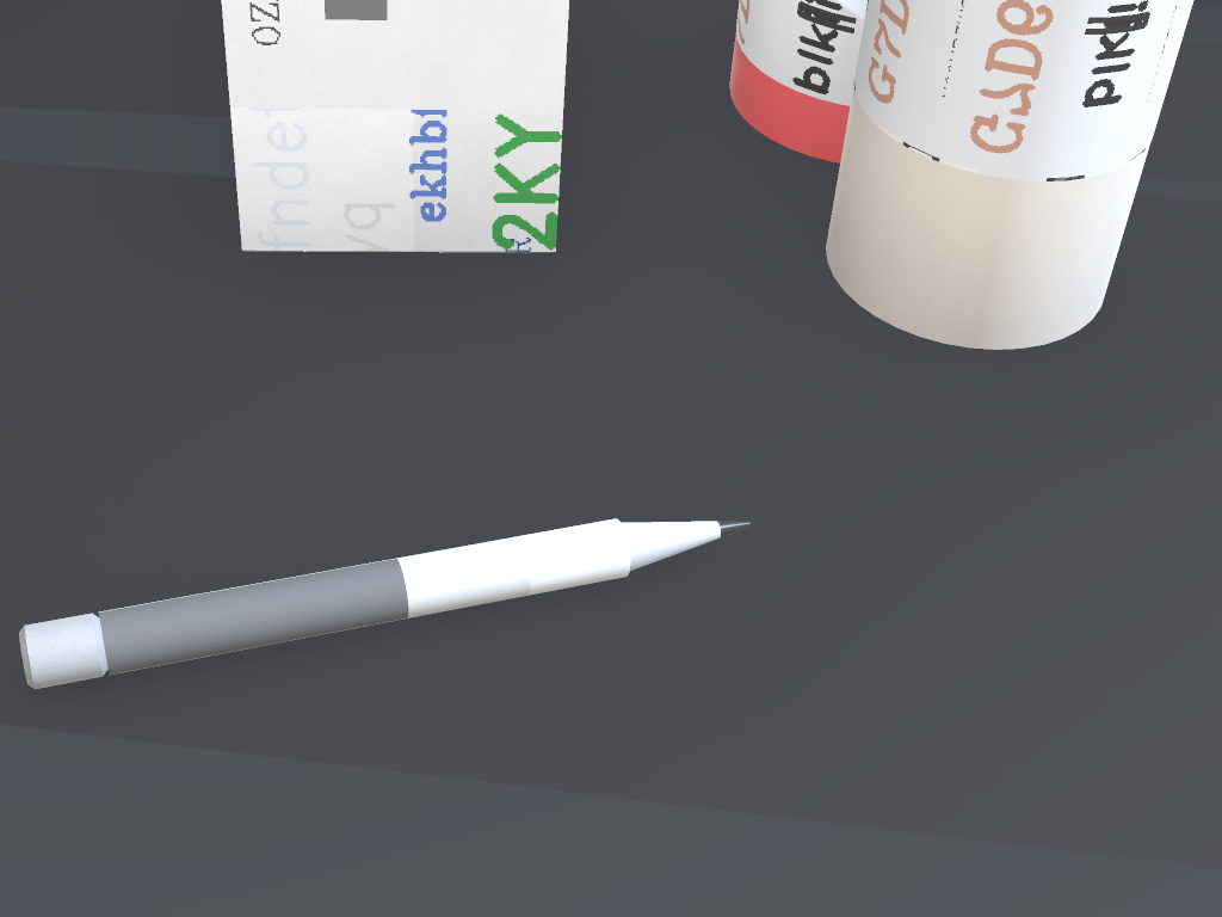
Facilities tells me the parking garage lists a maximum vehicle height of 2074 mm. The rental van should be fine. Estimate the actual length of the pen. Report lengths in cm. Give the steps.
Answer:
Depth ≈ 29.6 cm
Opposite edges: (23, 658), (750, 526)
Size in the image = sqrt((750 - 23)^2 + (658 - 526)^2) = 739 px
Focal length ≈ 1810 px
Physical size = depth * size in the image / focal length = 29.6 * 739 / 1810 = 12.1 cm
